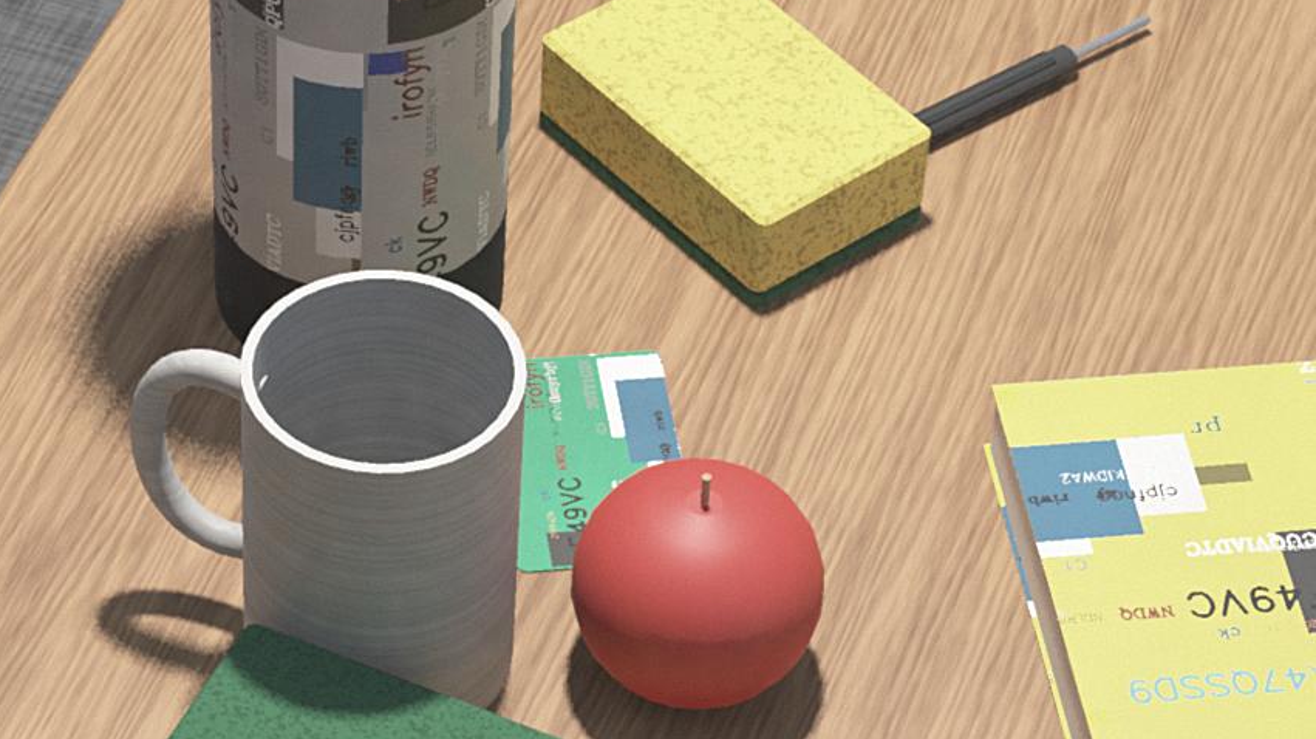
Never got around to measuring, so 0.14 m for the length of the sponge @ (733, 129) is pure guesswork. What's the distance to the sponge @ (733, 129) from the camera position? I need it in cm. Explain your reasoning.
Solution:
Physical span ≈ 11.4 cm
Edges: (596, 9), (872, 246)
Apparent span = √((872 − 596)² + (246 − 9)²) = 364 px
Focal length ≈ 4910 px
Depth = focal length × physical span ÷ apparent span = 4910 × 11.4 ÷ 364 = 153.8 cm
